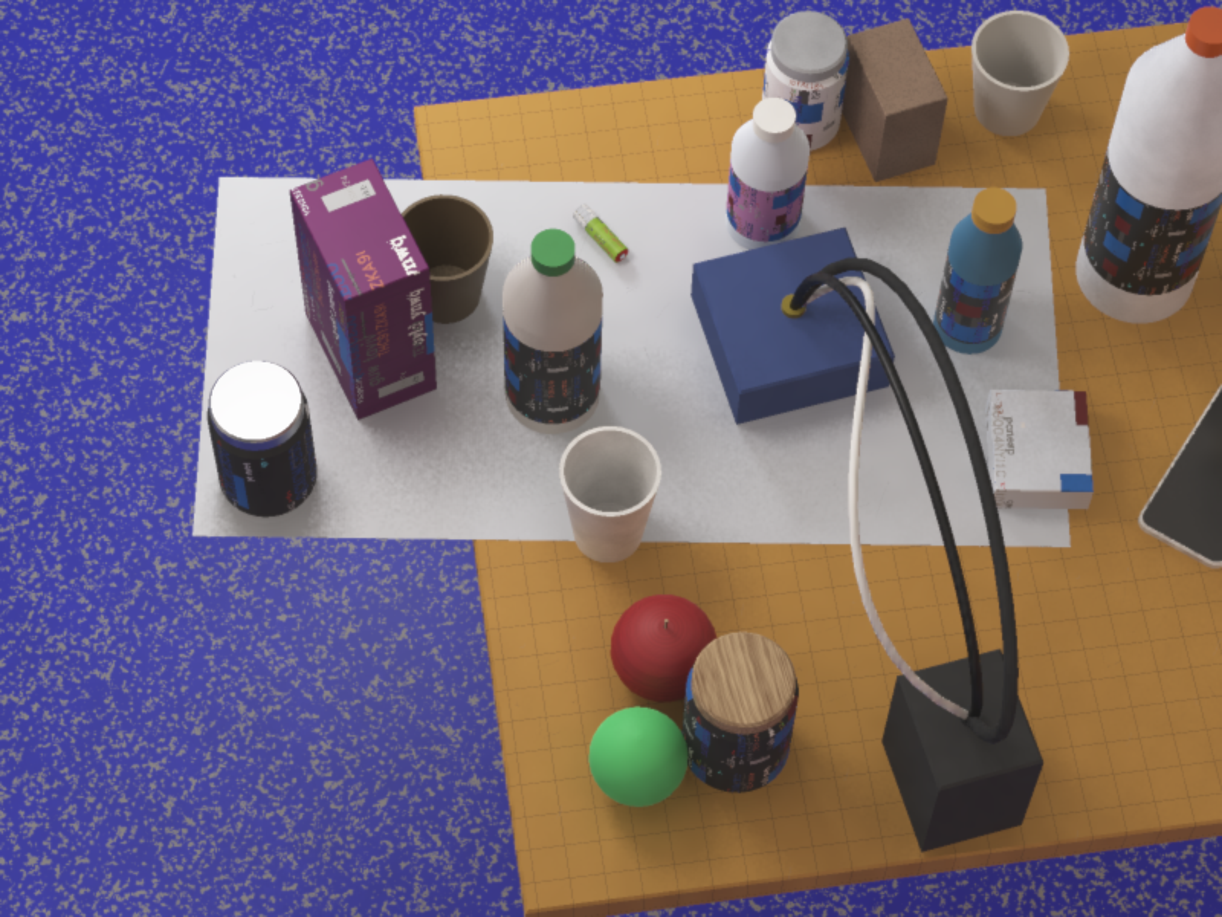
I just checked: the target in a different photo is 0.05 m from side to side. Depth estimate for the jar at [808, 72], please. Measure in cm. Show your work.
True size ~ 5.8 cm
Endpoints: (765, 74), (844, 85)
Apparent size = sqrt((844 - 765)**2 + (85 - 74)**2) = 80 px
Focal length ~ 3190 px
Depth = focal length * true size / apparent size = 3190 * 5.8 / 80 = 231.3 cm
